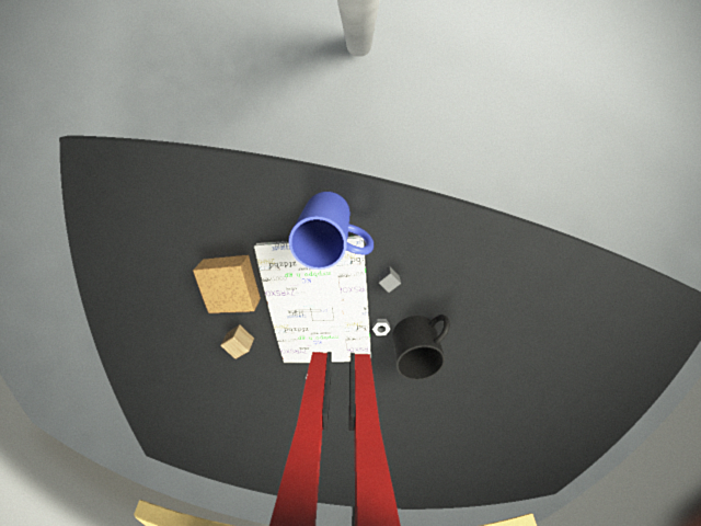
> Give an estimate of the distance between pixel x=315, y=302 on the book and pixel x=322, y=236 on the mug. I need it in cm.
Around 12.1 cm, point to point.
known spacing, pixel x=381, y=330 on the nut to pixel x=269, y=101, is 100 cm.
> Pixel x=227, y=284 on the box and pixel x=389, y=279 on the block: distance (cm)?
I get 25.9 cm.
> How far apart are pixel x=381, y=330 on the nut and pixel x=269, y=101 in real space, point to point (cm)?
100 cm
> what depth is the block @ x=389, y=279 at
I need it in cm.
The depth is 49.1 cm.
